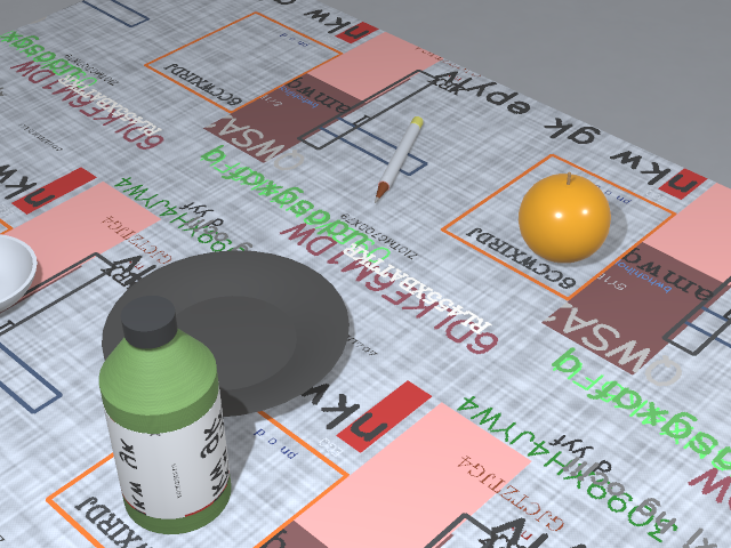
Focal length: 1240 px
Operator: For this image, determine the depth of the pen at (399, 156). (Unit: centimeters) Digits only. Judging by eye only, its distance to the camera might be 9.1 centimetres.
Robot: 105
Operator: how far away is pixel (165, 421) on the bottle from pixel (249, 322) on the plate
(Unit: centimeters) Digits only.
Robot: 21.2
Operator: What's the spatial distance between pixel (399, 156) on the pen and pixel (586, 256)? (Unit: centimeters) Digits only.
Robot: 19.9
